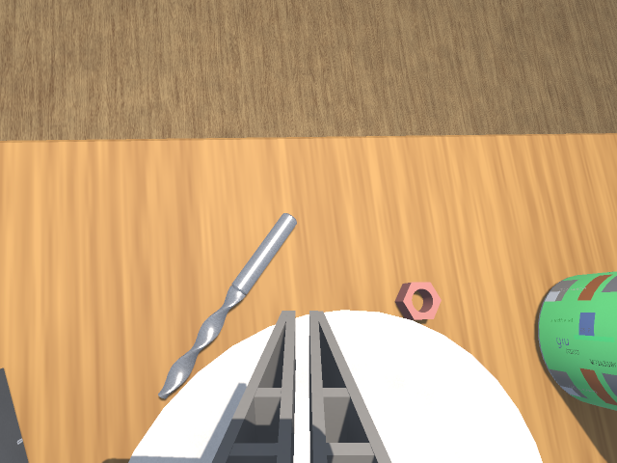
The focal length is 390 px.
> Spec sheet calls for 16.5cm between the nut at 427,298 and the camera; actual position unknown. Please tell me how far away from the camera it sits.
About 20.9cm
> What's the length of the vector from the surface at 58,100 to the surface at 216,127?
About 43.9cm
